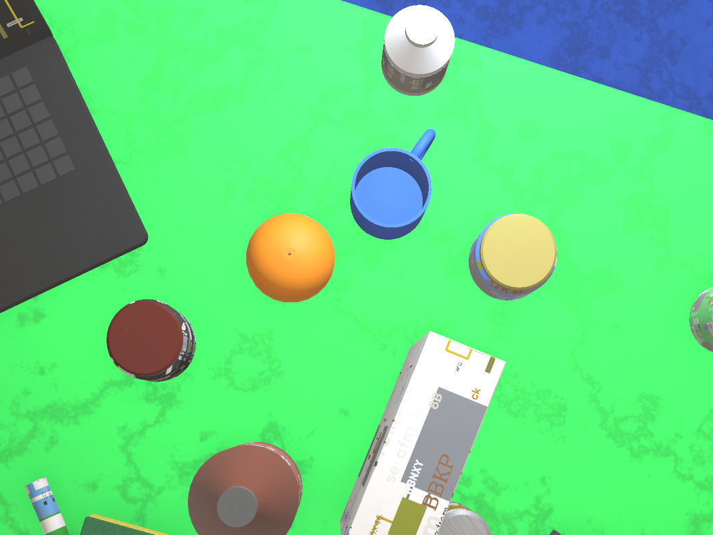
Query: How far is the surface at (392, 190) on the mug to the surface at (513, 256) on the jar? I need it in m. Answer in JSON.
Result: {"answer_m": 0.16}
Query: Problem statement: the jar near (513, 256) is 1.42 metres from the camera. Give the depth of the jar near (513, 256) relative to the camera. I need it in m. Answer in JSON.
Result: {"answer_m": 1.42}
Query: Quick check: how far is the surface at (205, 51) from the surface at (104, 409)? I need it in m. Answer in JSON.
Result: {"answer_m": 0.36}
